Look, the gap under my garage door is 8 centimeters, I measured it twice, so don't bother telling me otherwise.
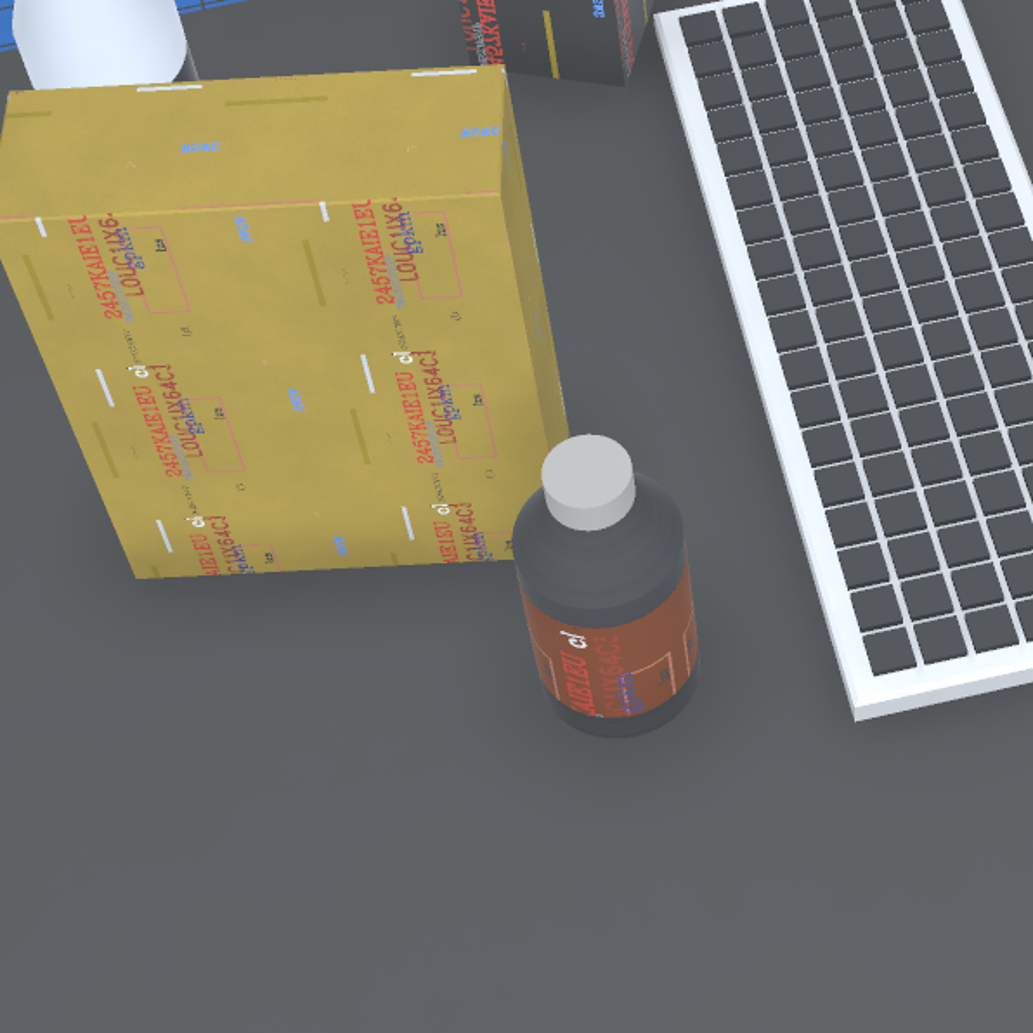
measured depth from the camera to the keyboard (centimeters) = 106
